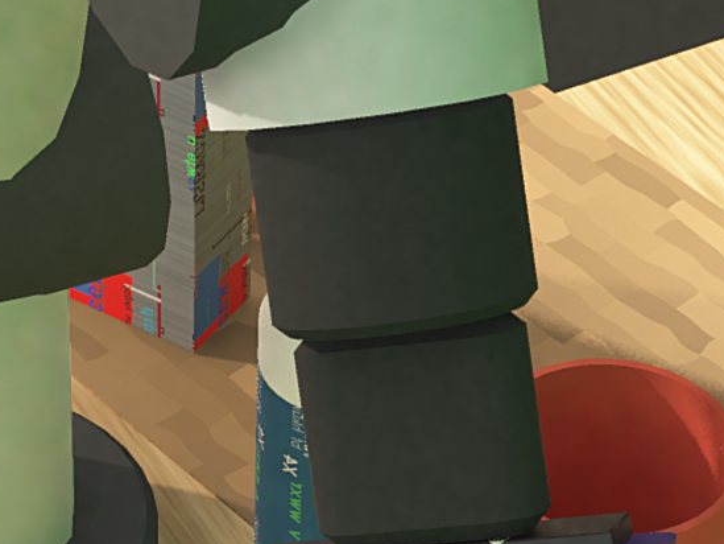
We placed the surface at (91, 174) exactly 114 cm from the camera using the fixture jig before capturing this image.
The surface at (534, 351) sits 140 cm from the camera.
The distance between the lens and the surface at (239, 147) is 136 cm.
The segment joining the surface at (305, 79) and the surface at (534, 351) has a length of 57 cm.
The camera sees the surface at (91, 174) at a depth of 114 cm.
